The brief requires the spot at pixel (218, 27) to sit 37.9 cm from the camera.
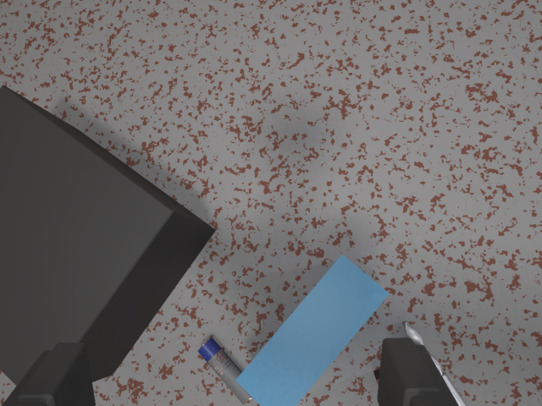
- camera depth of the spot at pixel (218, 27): 37.5 cm
